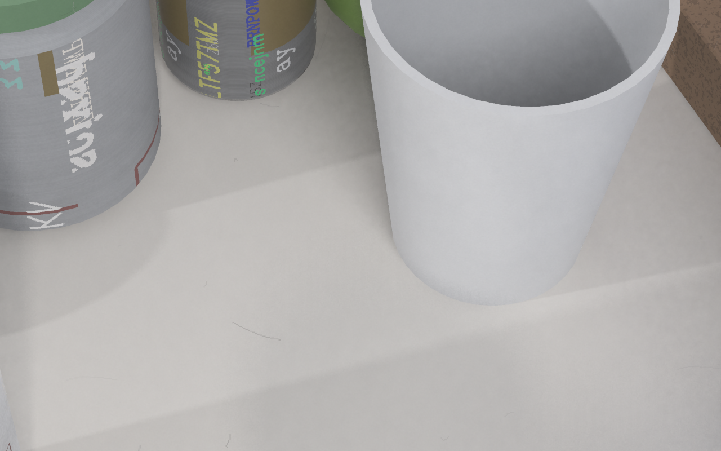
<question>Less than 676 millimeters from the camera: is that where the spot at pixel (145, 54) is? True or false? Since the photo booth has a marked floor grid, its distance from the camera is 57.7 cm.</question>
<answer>true</answer>
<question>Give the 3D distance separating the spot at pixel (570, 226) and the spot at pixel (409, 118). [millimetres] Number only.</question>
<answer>71</answer>
